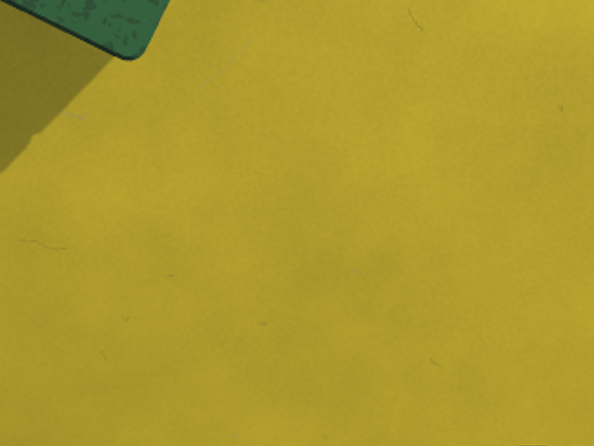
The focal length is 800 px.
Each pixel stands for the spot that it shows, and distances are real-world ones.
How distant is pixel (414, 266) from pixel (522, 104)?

about 4 cm

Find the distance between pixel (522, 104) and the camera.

about 16.3 cm

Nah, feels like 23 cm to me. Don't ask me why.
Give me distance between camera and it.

about 16.3 cm

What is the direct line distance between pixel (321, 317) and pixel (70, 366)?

about 5.8 cm

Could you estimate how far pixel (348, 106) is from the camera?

about 15.8 cm

